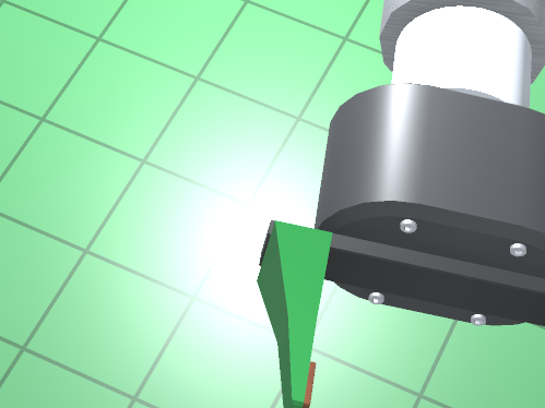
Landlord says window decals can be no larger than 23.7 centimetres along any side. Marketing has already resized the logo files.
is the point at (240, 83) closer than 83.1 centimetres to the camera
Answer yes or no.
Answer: yes
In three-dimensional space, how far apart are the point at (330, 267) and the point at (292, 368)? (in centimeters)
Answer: 4.4 centimetres
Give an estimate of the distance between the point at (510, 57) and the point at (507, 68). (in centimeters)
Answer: 0.6 centimetres
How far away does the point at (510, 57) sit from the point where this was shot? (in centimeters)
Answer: 47.5 centimetres
